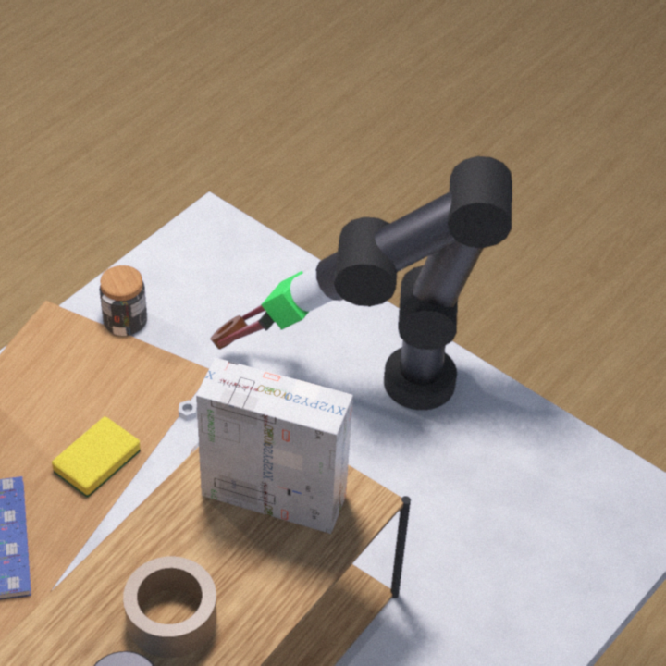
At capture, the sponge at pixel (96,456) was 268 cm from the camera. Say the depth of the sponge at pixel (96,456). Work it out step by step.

Depth ≈ 268.0 cm, as given
No estimate is needed, so the answer is 268.0 cm.
